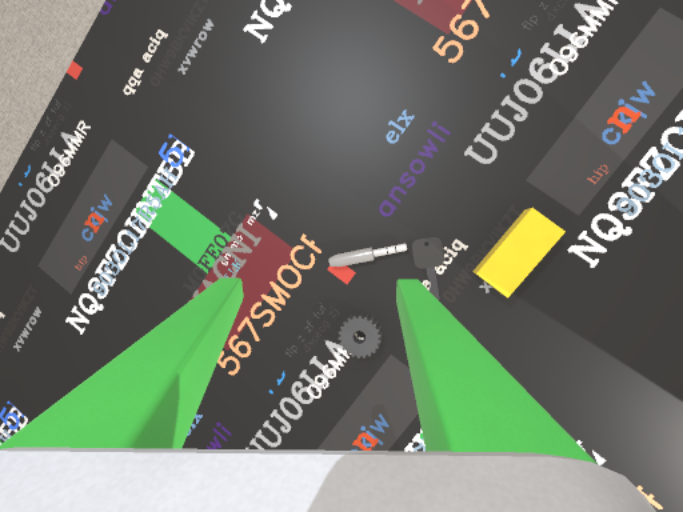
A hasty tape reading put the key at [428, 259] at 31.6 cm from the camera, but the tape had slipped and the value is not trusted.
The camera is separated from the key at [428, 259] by 33.6 cm.
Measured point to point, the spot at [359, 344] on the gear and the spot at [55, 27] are 160.7 cm apart.
